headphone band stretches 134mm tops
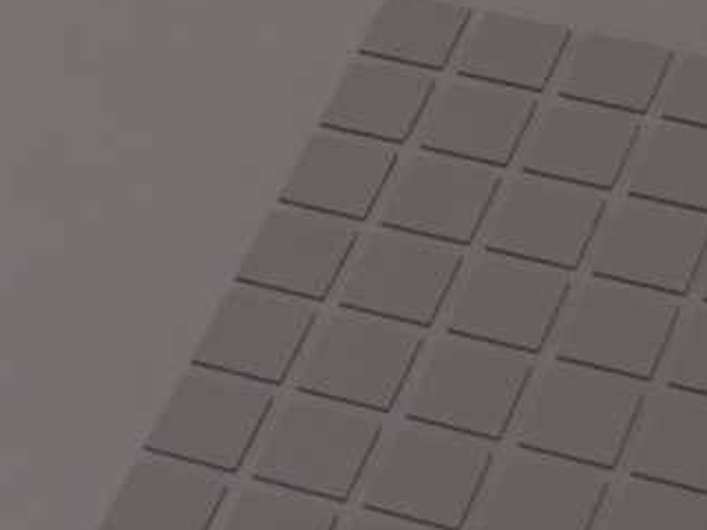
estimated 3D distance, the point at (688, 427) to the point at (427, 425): 42mm.
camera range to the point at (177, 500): 487mm.
